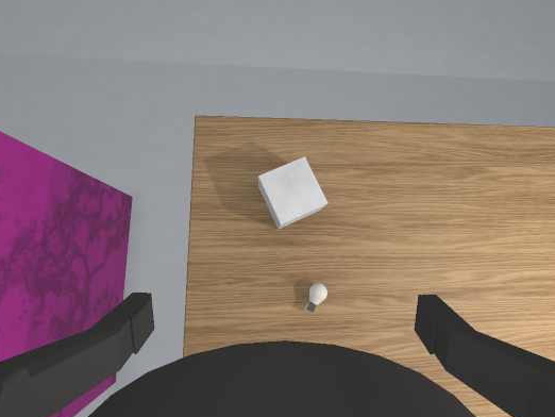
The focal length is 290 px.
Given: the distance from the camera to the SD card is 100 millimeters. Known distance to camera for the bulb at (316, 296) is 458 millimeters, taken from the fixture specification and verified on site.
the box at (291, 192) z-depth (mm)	446
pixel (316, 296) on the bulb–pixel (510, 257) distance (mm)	377
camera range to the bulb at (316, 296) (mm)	458
